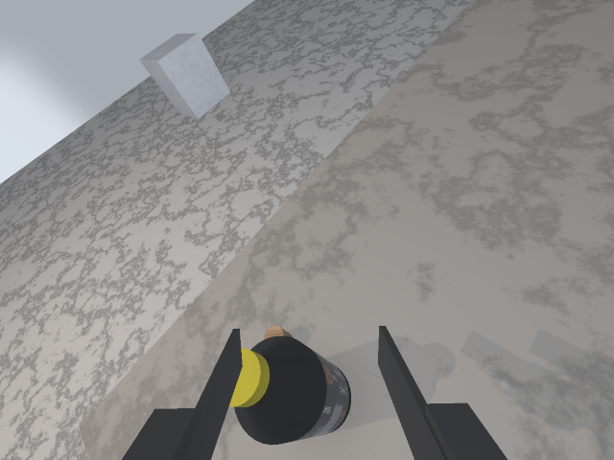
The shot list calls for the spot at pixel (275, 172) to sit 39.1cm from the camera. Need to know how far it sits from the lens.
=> I'd estimate 166.4cm.
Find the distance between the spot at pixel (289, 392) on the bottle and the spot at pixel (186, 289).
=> approx 134.6cm
